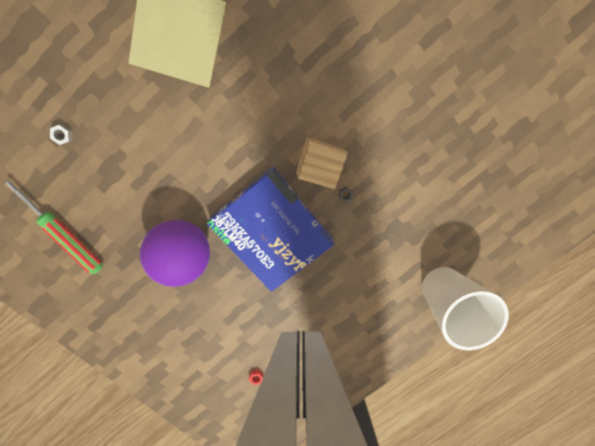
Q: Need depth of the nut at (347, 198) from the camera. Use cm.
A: 38.5 centimeters
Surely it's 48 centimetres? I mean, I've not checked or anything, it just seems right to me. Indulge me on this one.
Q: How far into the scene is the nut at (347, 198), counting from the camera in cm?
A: 38.5 centimeters
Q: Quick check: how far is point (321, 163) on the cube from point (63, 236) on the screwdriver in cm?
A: 27.2 centimeters
